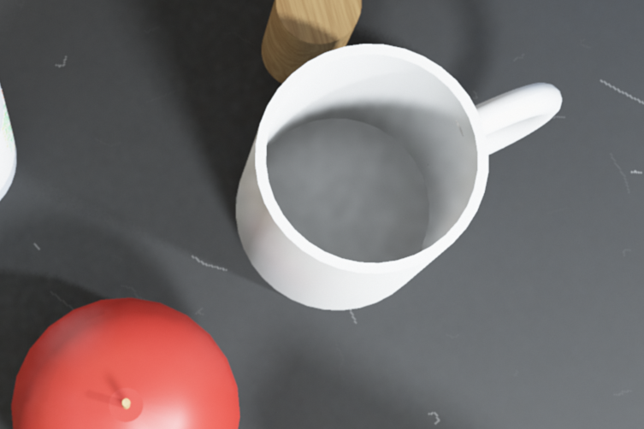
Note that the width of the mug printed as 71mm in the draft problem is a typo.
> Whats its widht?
70mm
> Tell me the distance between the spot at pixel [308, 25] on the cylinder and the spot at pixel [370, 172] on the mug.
75mm
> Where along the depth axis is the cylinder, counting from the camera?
627mm
